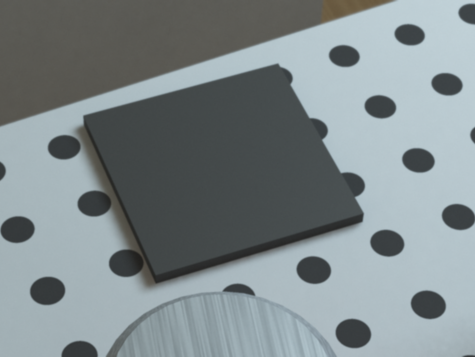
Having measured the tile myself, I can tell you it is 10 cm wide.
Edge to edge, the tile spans 10 cm.
